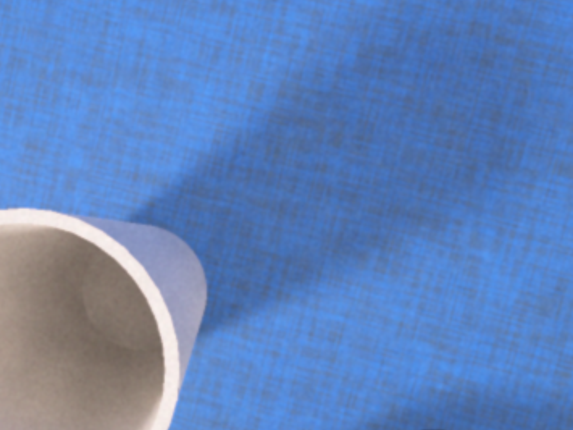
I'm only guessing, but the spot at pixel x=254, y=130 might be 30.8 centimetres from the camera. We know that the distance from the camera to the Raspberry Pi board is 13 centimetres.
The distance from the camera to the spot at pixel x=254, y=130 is 25.7 centimetres.
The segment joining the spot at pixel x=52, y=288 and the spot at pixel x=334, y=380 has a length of 10.1 centimetres.
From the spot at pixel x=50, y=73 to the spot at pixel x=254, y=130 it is 7.5 centimetres.
